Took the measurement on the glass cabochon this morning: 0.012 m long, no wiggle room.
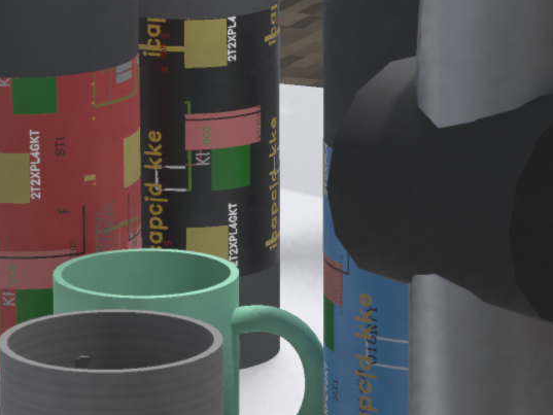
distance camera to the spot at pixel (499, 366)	1.44 m
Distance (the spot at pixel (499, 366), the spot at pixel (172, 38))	0.44 m
